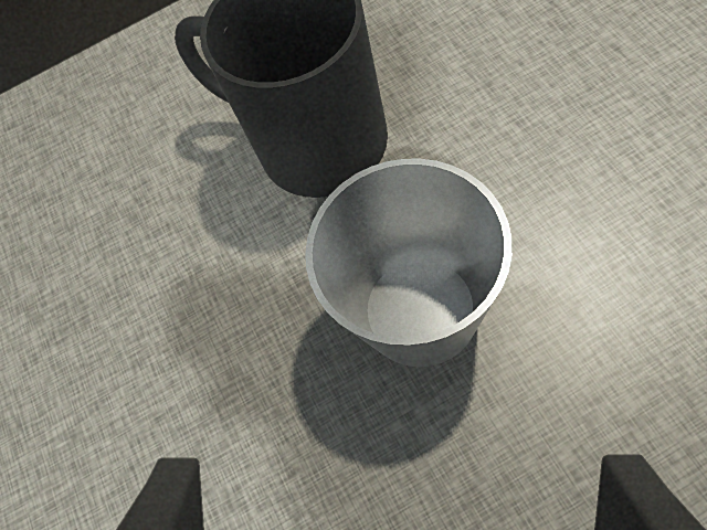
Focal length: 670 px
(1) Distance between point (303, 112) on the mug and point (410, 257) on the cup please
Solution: Approximately 3.7 inches
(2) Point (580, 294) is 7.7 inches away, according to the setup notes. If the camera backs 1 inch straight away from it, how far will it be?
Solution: 8.7 inches
